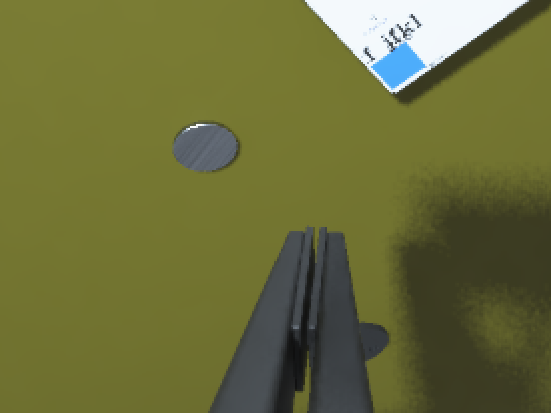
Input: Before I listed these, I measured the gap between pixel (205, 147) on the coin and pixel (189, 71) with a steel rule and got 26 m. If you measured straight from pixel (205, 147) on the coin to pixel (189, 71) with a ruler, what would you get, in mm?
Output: 26 m can't be right. It looks like about 26 millimetres.
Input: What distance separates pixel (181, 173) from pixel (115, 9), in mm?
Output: ~58 millimetres
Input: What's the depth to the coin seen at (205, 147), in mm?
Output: ~211 millimetres
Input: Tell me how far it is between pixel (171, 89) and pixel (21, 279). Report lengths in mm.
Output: ~89 millimetres
